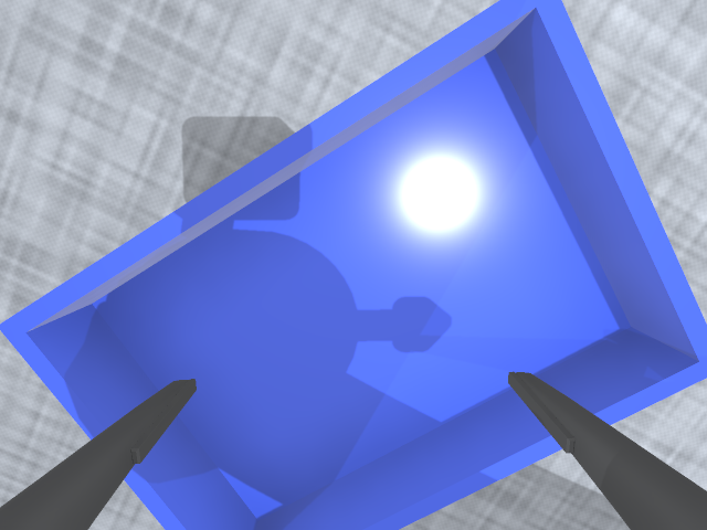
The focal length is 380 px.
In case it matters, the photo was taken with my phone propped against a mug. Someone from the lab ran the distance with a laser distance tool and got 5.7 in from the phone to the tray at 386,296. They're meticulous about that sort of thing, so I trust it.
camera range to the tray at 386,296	5.7 in
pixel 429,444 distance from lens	5.9 in
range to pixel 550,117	4.7 in
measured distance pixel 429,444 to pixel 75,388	4.9 in
